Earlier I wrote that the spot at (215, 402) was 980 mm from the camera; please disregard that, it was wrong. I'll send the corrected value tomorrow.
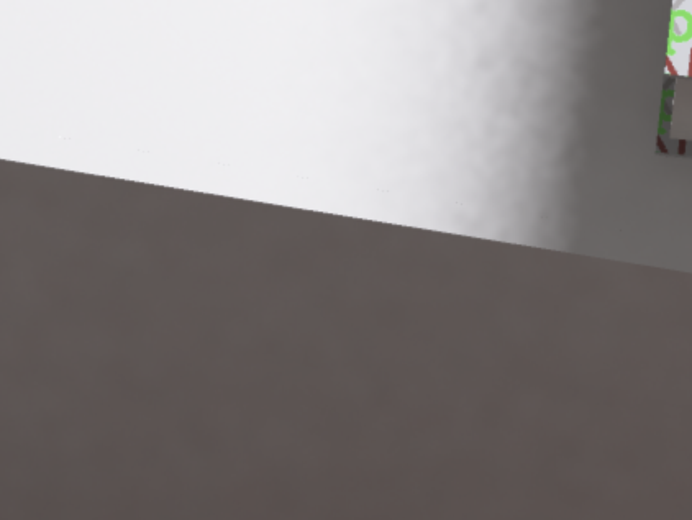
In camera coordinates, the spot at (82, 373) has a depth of 835 mm.
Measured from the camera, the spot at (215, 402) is 836 mm away.
